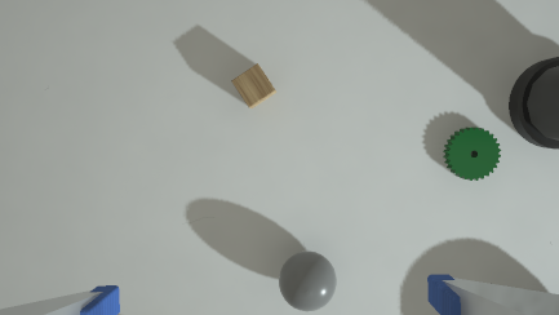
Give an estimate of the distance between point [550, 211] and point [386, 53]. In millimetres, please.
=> 234
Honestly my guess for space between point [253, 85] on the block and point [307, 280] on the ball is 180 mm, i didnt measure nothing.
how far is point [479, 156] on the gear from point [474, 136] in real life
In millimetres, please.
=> 21
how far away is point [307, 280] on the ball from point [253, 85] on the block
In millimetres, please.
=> 187
